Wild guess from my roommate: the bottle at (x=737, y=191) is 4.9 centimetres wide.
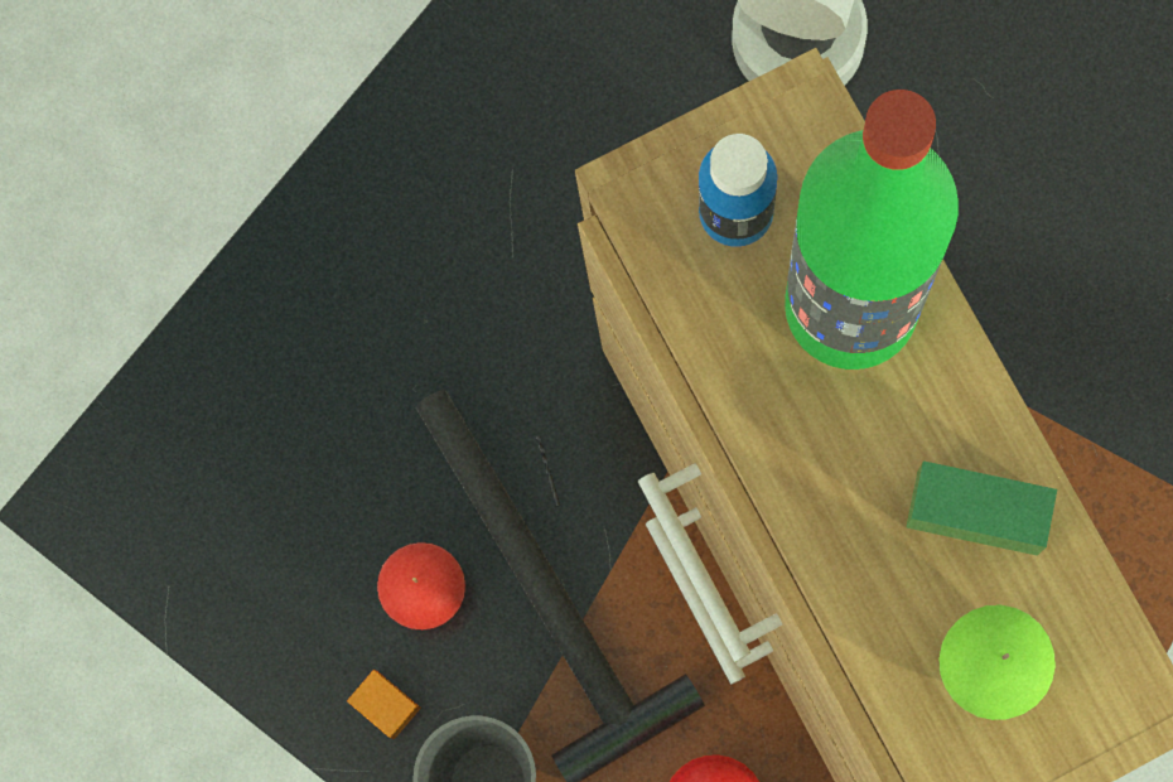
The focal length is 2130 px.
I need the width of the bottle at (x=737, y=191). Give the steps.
Depth ≈ 114.3 cm
Opposite edges: (699, 190), (776, 190)
Apparent span = 776 − 699 = 77 px
Physical span = depth × apparent span ÷ focal length = 114.3 × 77 ÷ 2130 = 4.1 cm
